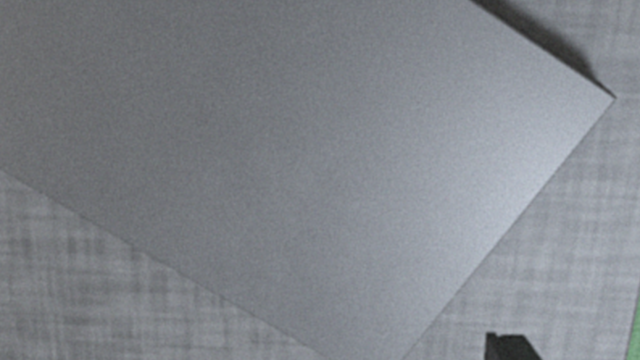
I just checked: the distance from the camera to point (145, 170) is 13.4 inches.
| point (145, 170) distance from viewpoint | 13.4 inches. |
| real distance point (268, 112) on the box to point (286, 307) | 3.1 inches. |
